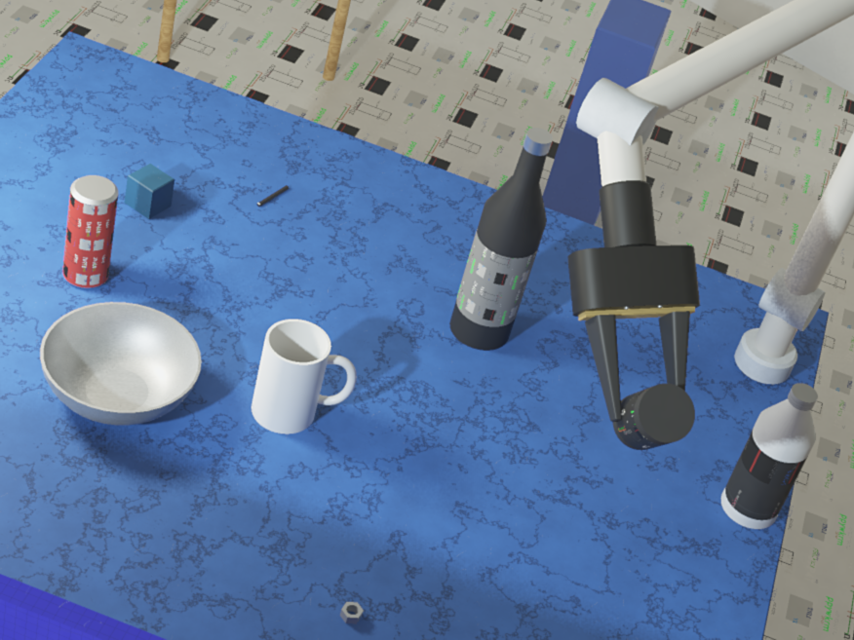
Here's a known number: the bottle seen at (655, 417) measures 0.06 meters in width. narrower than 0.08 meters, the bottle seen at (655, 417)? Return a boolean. true
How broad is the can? approximately 0.06 meters
